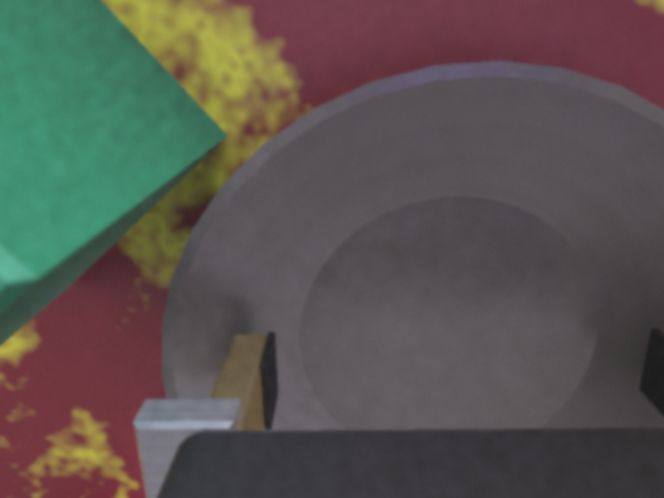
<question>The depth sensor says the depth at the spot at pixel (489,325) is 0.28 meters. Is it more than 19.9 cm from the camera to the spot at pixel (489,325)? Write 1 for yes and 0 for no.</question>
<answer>1</answer>
